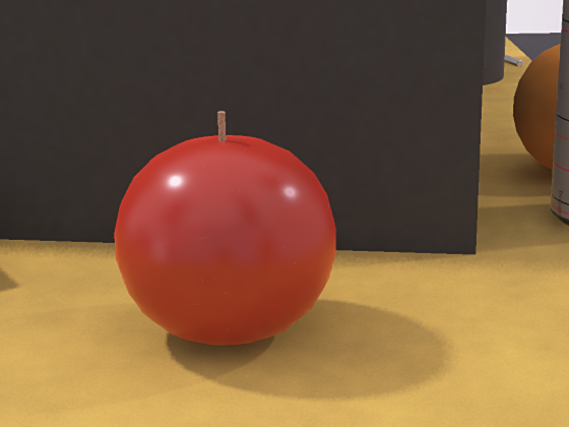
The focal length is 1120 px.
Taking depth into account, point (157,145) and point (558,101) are 183 mm apart.
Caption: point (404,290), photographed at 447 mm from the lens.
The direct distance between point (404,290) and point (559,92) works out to 130 mm.
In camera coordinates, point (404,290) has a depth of 447 mm.
